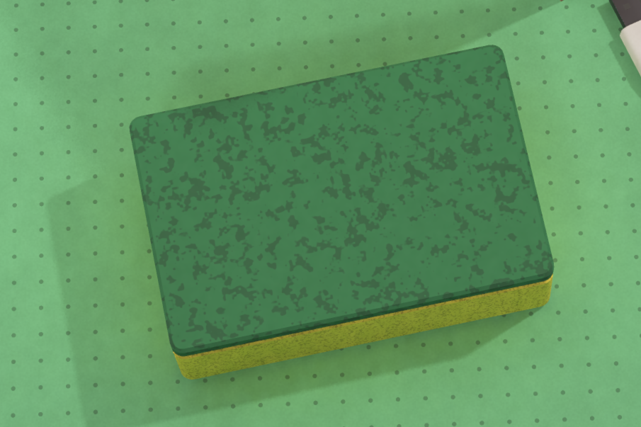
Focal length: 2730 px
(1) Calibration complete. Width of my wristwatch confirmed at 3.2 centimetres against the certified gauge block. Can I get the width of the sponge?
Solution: 8 centimetres
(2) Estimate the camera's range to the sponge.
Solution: 79.8 centimetres
